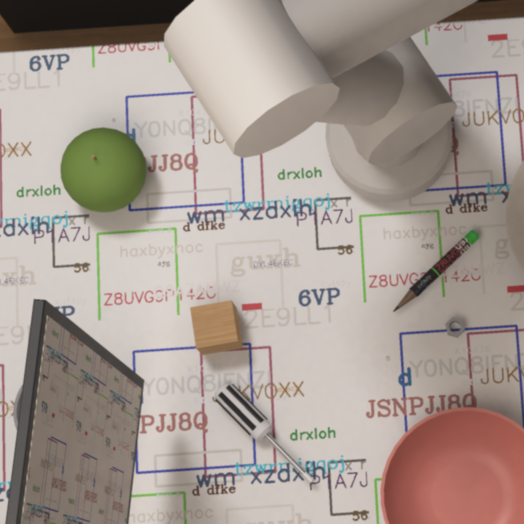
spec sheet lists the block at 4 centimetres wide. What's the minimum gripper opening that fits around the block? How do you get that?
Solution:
Actual size ≈ 4.0 cm (your figure)
No estimate is needed, so the answer is 4.0 cm.
